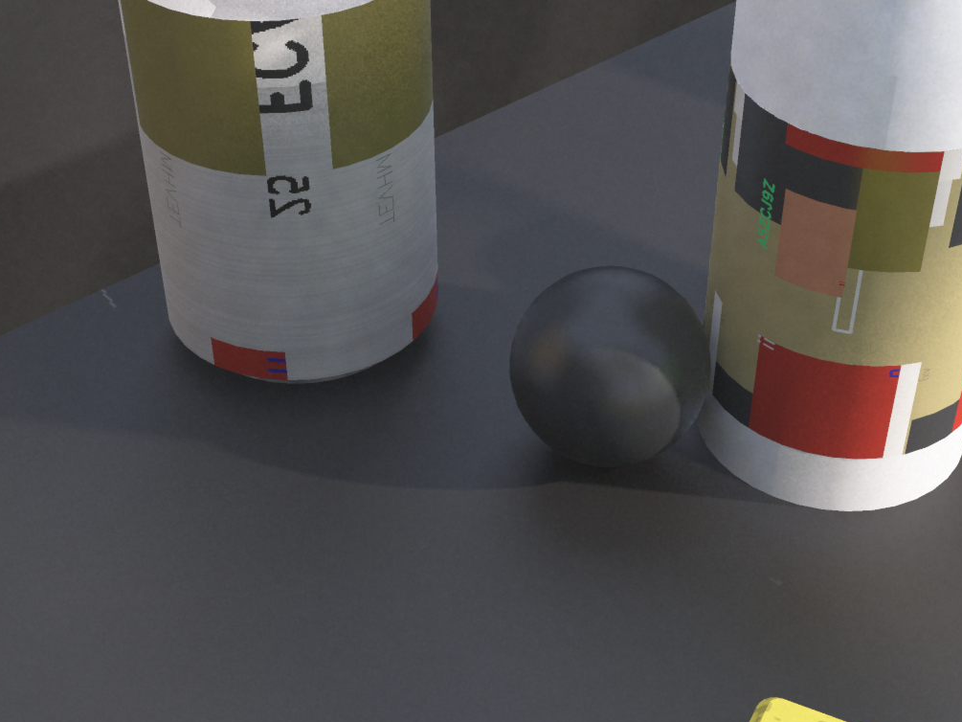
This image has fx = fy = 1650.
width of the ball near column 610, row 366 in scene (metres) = 0.041
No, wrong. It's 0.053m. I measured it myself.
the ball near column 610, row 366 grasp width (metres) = 0.053
